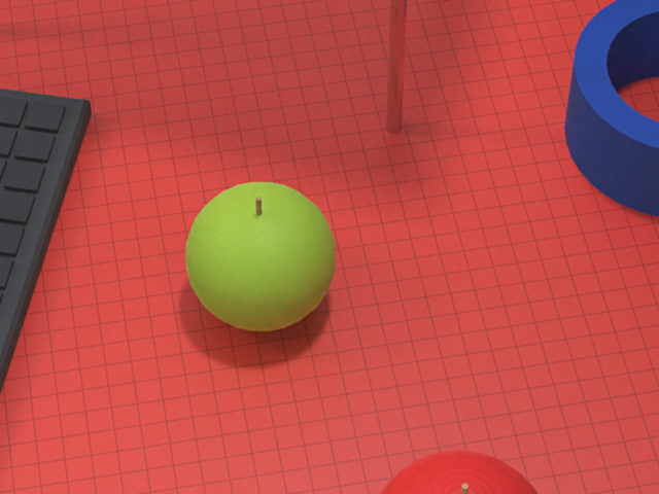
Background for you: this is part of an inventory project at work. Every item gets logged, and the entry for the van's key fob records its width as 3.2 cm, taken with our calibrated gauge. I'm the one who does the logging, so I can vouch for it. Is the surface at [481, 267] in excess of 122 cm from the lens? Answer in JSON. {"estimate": false}
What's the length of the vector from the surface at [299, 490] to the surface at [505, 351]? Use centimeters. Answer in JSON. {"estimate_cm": 11.8}
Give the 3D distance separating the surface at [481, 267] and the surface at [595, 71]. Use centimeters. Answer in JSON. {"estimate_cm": 10.8}
